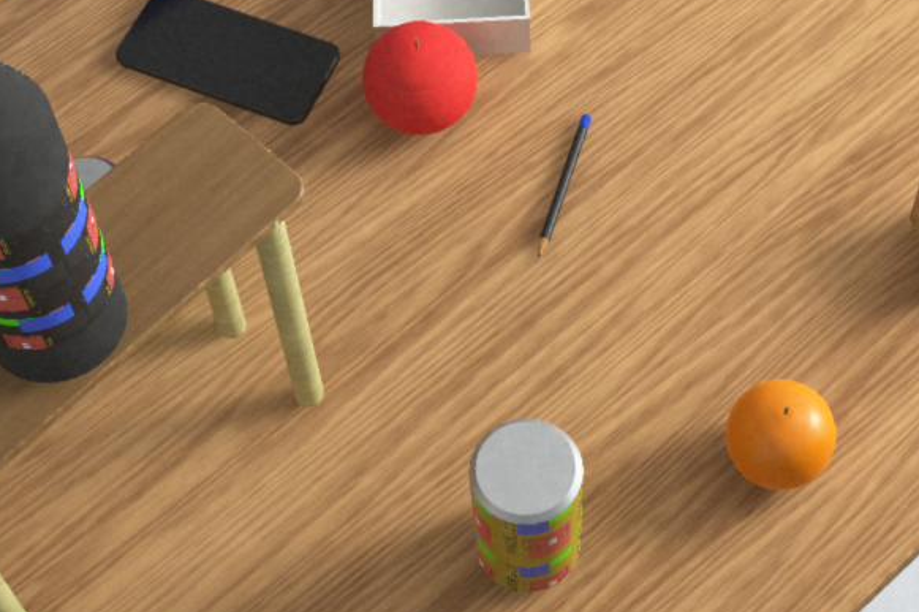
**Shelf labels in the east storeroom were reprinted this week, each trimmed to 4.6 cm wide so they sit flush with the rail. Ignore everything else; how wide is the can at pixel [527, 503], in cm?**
6.2 cm

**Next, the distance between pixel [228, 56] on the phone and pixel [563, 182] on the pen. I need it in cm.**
26.5 cm

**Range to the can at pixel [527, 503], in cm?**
113.4 cm

